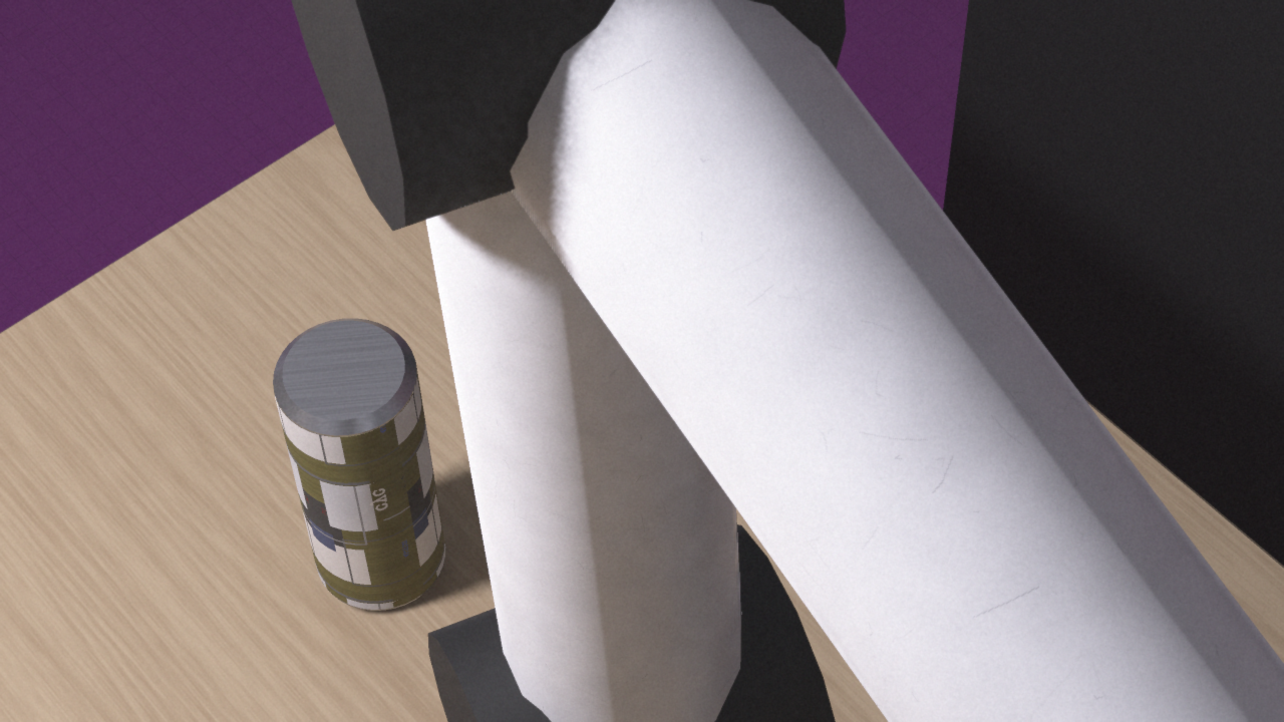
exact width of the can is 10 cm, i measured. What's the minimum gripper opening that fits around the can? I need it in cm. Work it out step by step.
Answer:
Actual size = 10.0 cm (given)
There's nothing to calculate: the width is 10.0 cm.
